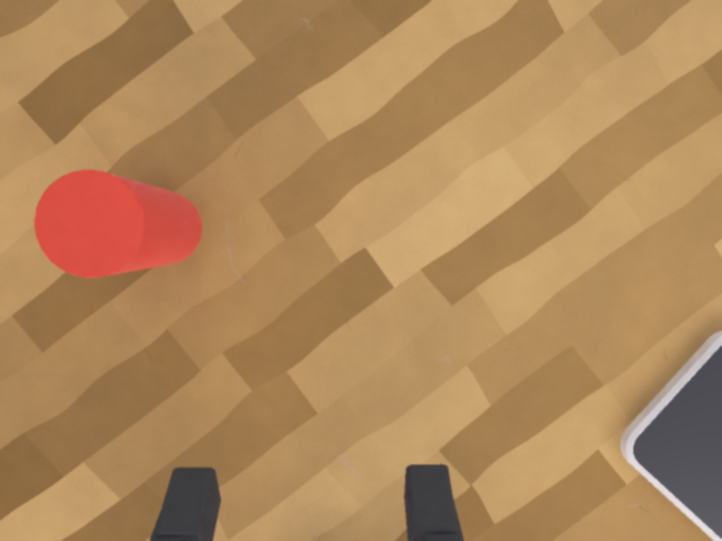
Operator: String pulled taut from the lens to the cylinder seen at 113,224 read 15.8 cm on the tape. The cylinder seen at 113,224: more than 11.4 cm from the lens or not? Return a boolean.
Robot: true
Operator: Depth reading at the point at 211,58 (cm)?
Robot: 22.9 cm
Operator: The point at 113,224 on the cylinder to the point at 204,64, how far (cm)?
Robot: 9.6 cm
